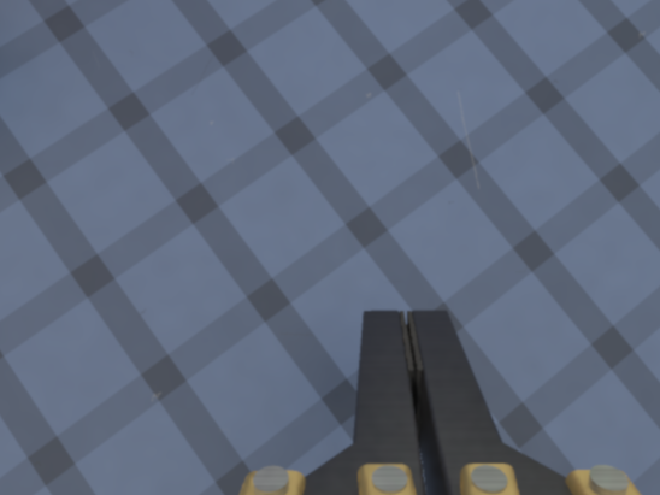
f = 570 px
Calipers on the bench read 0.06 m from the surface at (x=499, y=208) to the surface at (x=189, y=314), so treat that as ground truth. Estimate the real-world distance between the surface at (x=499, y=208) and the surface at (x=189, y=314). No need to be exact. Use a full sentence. Measured in 3D, the distance from the surface at (x=499, y=208) to the surface at (x=189, y=314) is 0.06 m.
